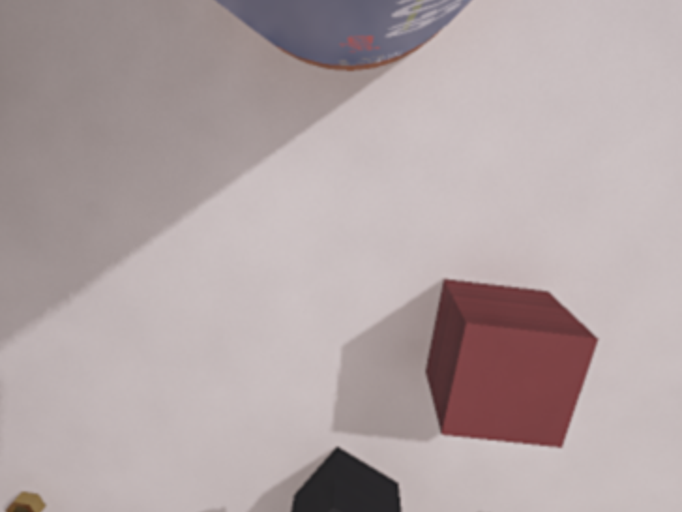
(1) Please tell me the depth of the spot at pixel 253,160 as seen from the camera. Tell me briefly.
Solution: The distance from the camera to the spot at pixel 253,160 is 12.7 cm.
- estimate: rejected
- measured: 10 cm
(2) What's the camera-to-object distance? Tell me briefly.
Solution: The range from the camera to the spot at pixel 253,160 is 10 cm.
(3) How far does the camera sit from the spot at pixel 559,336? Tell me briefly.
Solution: Measured from the camera, the spot at pixel 559,336 is 8.2 cm away.
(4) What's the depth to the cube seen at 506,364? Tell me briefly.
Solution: The camera is separated from the cube seen at 506,364 by 8.4 cm.
